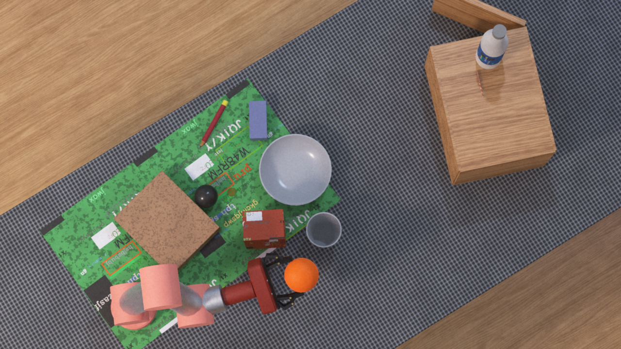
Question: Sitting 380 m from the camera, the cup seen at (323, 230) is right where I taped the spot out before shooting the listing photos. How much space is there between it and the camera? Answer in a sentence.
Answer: That 380 m doesn't fit this picture. I'd estimate 375 cm.

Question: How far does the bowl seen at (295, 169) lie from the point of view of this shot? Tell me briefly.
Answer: Maybe 377 cm.

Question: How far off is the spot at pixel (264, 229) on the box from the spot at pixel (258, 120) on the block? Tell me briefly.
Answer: Close to 31 cm.

